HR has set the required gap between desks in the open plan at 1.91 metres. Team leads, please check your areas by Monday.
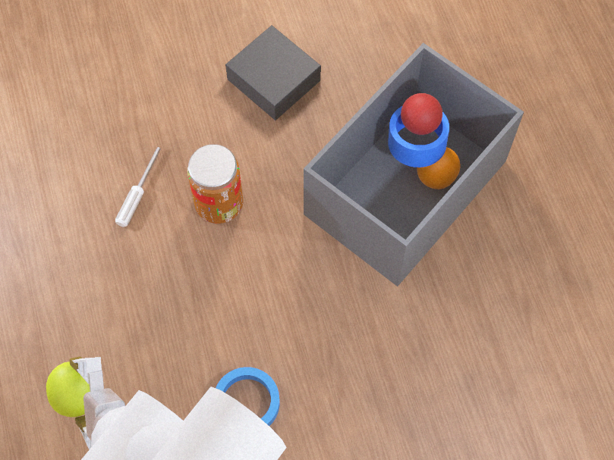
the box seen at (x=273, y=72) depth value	1.86 metres
